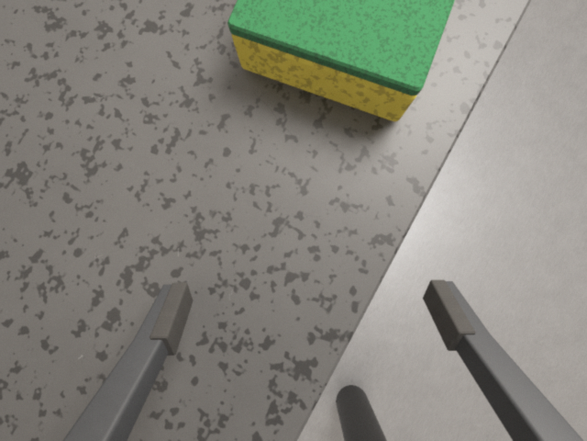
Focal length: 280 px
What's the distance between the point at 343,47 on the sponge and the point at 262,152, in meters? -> A straight line from the point at 343,47 on the sponge to the point at 262,152 would be 0.062m long.
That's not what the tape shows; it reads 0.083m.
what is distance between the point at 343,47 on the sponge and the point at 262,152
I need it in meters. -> The distance from the point at 343,47 on the sponge to the point at 262,152 is 0.083m.
